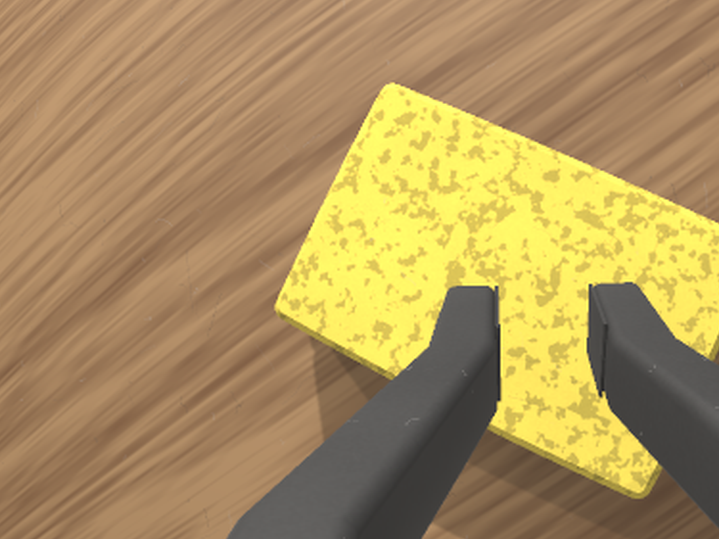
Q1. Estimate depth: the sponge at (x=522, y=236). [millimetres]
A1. It's about 169 millimetres away.

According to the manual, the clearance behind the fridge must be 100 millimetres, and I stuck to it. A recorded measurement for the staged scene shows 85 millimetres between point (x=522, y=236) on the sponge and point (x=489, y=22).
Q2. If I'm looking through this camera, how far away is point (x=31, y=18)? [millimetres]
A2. 299 millimetres from the camera.

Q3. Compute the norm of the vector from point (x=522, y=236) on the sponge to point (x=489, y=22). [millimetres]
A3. 85 millimetres

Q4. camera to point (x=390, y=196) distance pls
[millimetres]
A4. 198 millimetres from the camera.

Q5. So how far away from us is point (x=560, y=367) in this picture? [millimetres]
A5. The depth is 177 millimetres.

